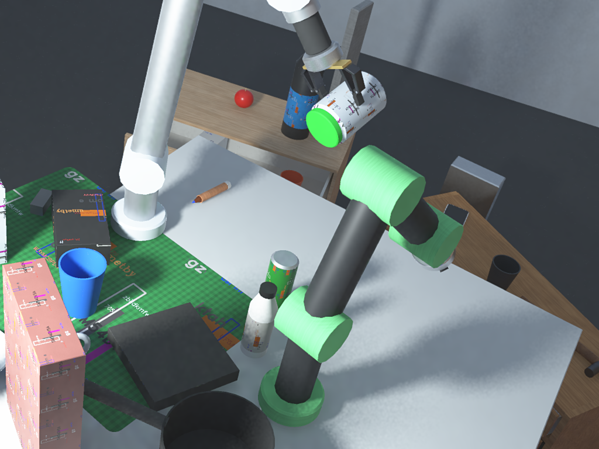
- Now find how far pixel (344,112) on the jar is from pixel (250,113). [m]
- approx. 1.09 m
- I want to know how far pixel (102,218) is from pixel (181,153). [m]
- approx. 0.37 m
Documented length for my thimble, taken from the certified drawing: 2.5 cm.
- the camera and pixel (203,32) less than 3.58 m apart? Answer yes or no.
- no
